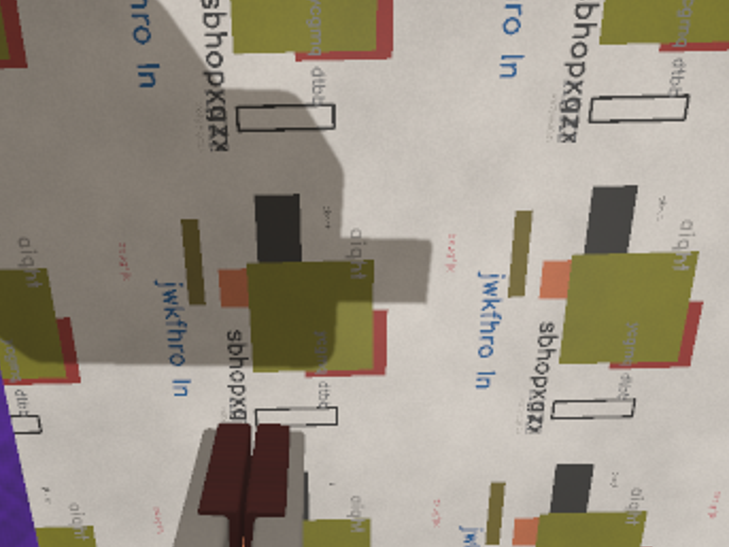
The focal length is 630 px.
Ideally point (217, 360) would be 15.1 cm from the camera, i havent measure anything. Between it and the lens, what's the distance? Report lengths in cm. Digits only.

17.9

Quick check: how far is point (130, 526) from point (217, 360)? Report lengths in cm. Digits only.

6.7

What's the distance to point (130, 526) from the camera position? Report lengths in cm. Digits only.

19.9

